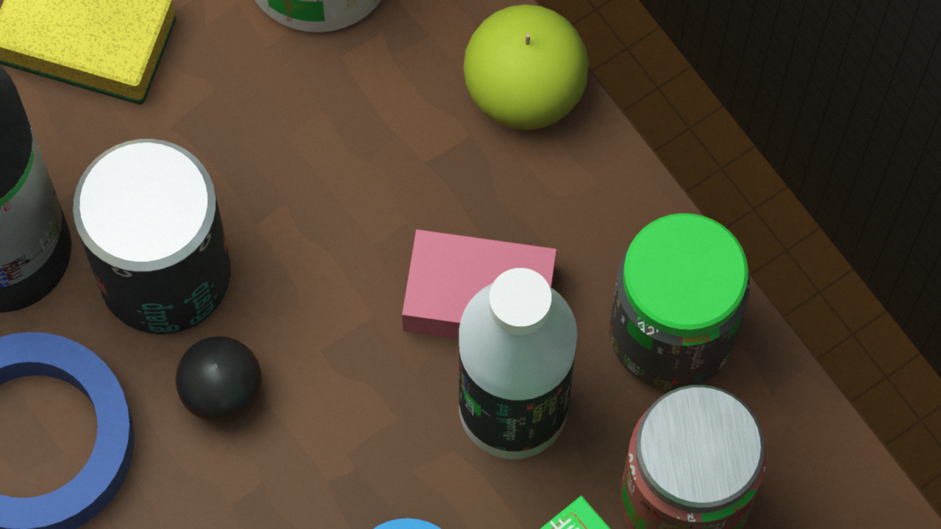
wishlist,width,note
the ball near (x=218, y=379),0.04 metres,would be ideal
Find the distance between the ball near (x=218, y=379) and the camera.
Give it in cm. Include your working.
Real span ≈ 4.6 cm
Edges: (188, 410), (249, 349)
Span in the image = √((249 - 188)² + (410 - 349)²) = 86 px
Focal length ≈ 2730 px
Distance from the camera = focal length × real span / span in the image = 2730 × 4.6 / 86 = 146.0 cm
